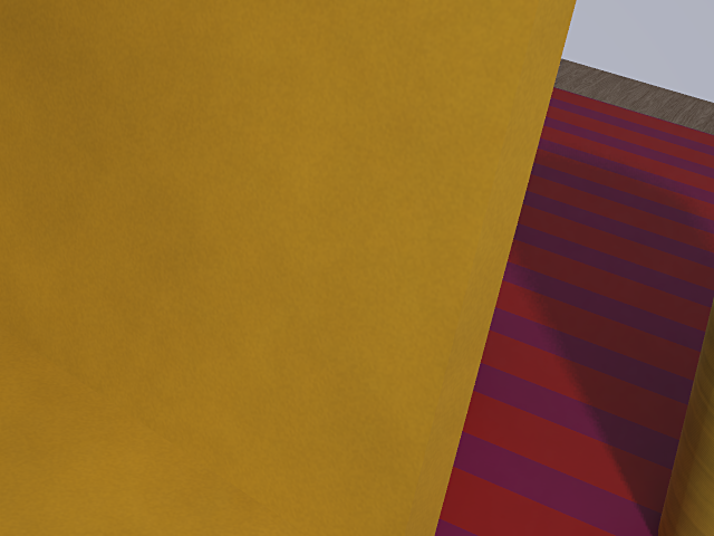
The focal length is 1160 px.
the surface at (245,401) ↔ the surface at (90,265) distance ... 4 cm.
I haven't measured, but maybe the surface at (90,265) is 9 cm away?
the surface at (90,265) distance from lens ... 21 cm.
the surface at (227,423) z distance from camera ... 20 cm.
